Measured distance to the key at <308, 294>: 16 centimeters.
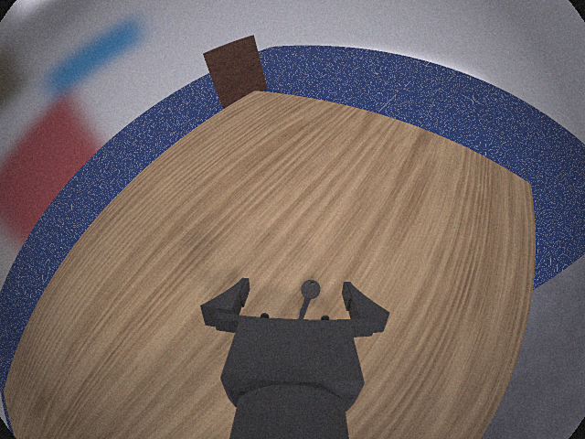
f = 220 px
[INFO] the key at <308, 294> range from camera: 16 centimeters
